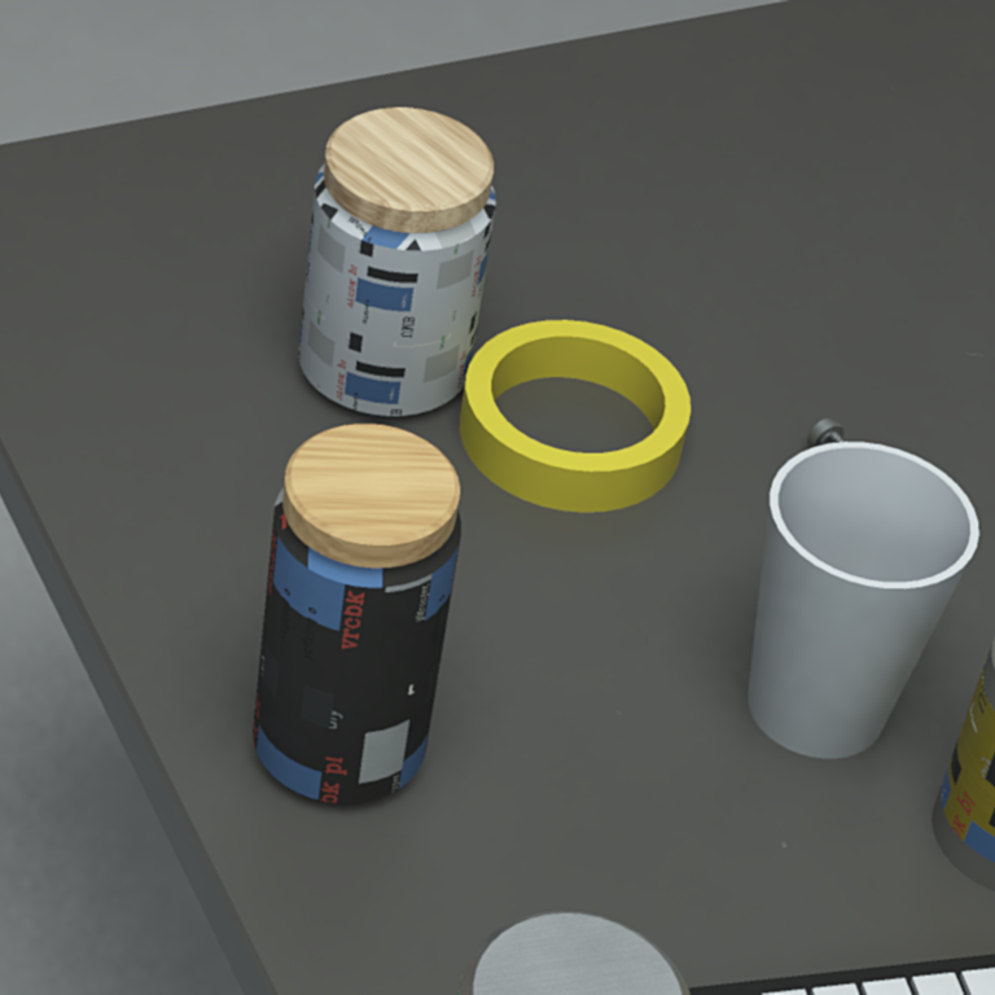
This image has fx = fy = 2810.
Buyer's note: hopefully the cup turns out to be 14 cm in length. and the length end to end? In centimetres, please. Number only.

12.4

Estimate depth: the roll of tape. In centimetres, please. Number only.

117.8

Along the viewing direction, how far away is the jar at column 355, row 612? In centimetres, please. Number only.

98.7

